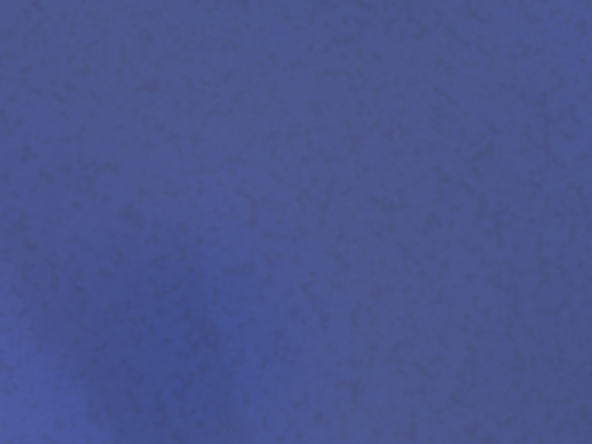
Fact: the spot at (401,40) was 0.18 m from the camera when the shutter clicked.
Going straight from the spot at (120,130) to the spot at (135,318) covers 0.04 m.
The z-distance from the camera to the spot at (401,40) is 0.18 m.
